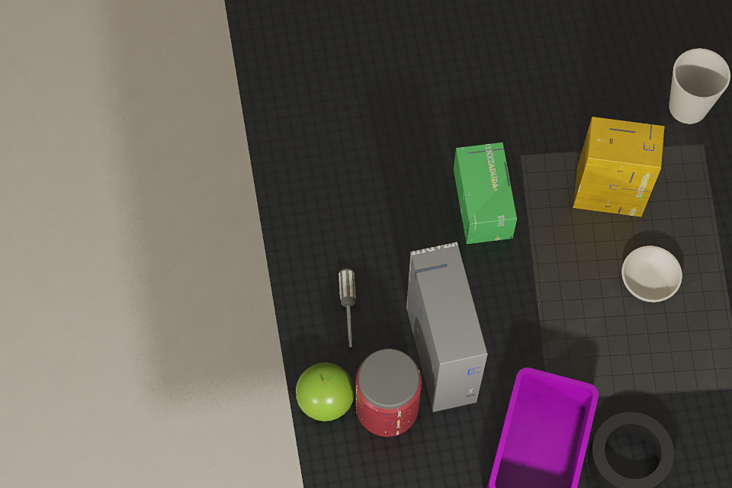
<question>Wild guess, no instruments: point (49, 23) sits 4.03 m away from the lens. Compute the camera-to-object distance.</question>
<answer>About 3.55 m</answer>
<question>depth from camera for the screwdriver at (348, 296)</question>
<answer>About 2.27 m</answer>
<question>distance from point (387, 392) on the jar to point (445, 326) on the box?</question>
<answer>About 0.12 m</answer>
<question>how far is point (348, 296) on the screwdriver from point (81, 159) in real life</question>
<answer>About 1.31 m</answer>
